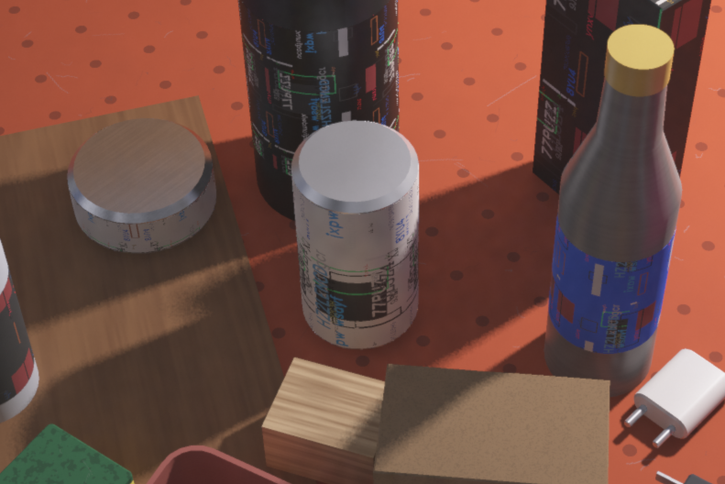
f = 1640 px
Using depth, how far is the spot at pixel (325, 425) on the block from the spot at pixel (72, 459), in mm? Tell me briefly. About 128 millimetres, straight-line.
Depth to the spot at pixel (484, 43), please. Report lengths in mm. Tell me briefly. 1081 millimetres from the camera.
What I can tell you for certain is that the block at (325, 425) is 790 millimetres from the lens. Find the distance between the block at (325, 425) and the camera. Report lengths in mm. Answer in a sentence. The depth is 790 millimetres.
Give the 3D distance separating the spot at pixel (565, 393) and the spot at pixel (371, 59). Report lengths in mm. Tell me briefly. 212 millimetres
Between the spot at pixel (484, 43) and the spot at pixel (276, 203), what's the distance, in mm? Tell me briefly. 186 millimetres
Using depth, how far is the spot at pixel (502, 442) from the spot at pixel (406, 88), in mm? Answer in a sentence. I get 332 millimetres.
